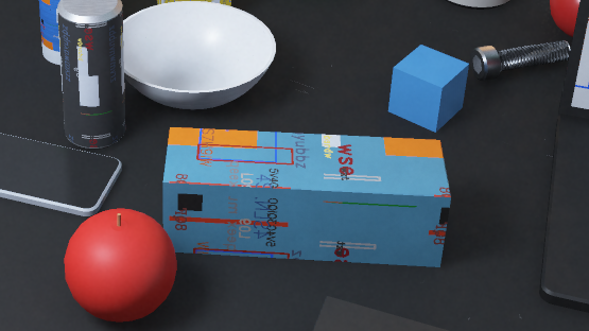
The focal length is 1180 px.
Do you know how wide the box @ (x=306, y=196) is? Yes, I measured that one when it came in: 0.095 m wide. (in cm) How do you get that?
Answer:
Actual size ≈ 9.5 cm (given)
No estimate is needed, so the answer is 9.5 cm.
